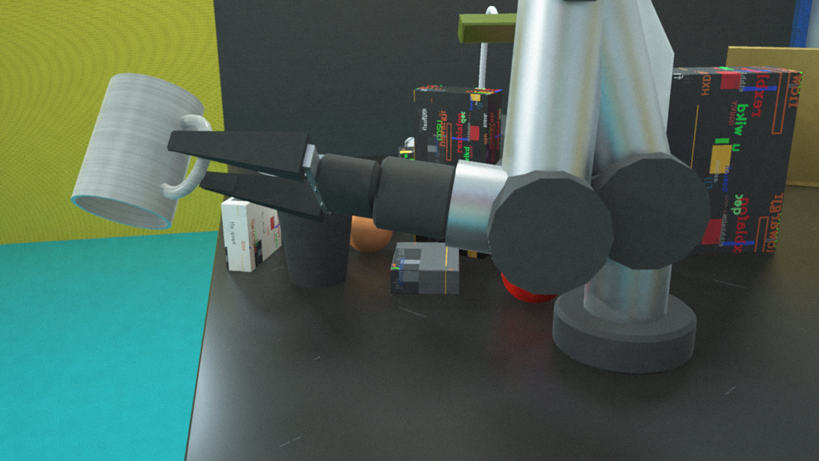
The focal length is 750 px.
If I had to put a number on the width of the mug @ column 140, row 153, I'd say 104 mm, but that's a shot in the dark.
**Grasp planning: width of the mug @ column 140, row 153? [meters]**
about 0.096 m

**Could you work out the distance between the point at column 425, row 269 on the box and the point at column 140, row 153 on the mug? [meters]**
about 0.302 m

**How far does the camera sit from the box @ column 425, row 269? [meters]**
about 0.758 m

